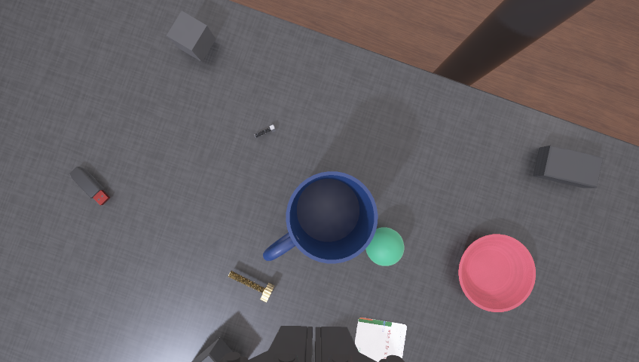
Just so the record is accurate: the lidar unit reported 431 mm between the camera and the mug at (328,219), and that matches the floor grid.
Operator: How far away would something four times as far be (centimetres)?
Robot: 172.4
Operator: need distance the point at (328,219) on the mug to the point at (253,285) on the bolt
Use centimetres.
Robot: 12.7
